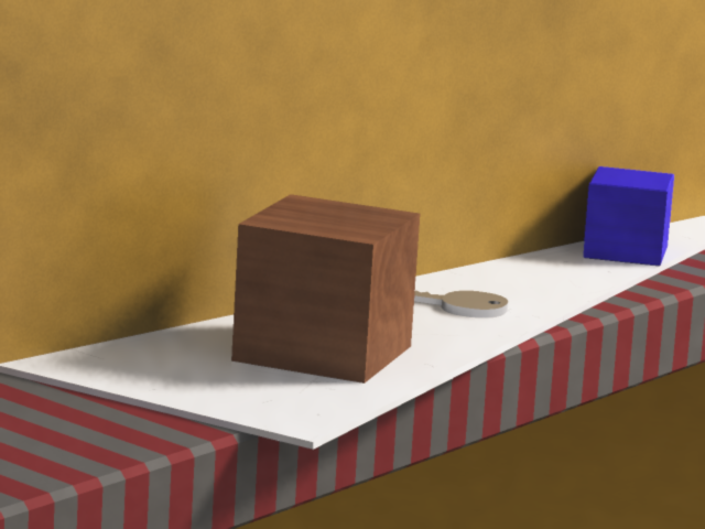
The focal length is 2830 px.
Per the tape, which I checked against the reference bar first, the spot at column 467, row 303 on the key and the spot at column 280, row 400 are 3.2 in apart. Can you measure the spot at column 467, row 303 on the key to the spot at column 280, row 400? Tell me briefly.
You said it's 3.2 in.
